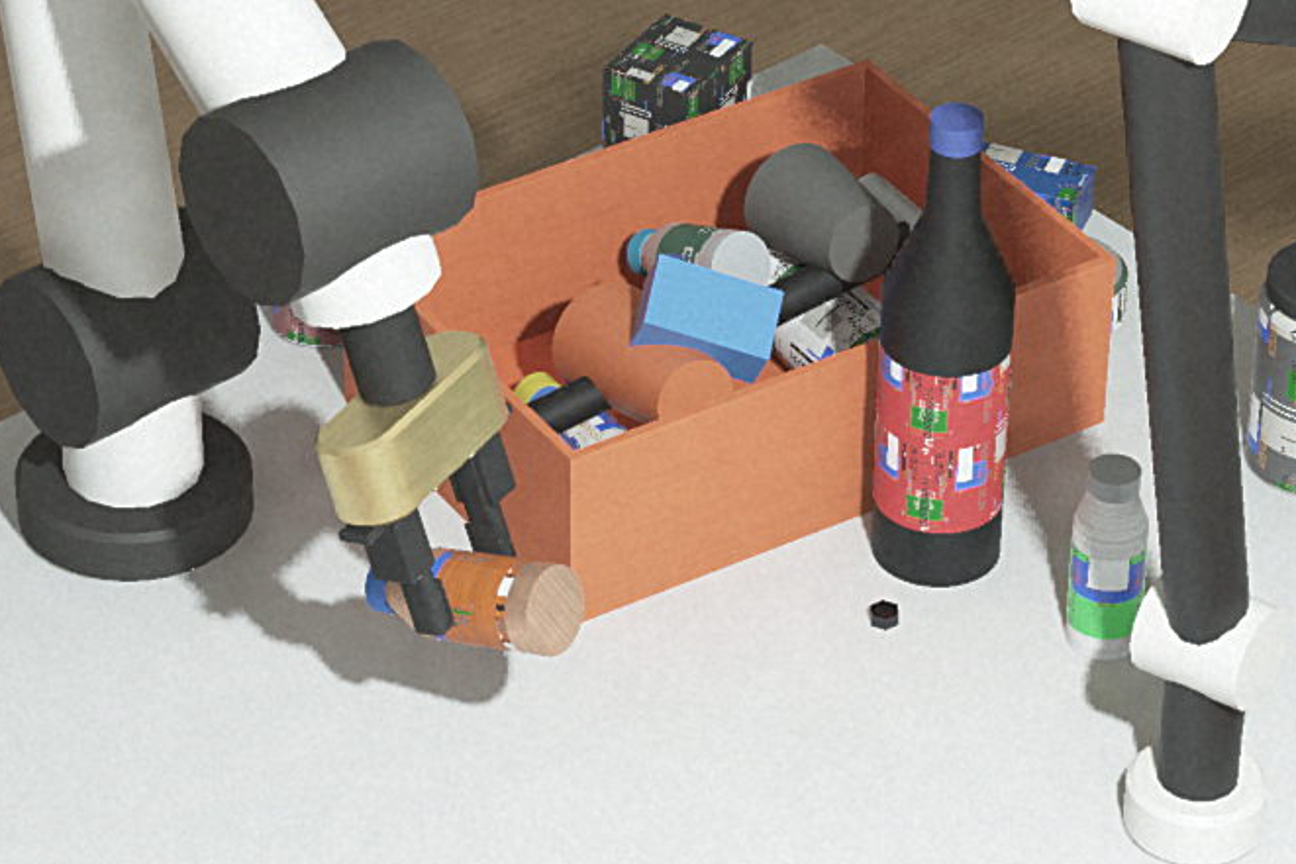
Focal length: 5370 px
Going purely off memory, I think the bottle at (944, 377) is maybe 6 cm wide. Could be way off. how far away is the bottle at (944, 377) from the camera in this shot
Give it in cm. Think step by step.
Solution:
Physical span ~ 7.5 cm
Opposite edges: (879, 342), (1012, 347)
Span in the image = sqrt((1012 - 879)**2 + (347 - 342)**2) = 133 px
Depth = focal length * physical span / span in the image = 5370 * 7.5 / 133 = 302.8 cm
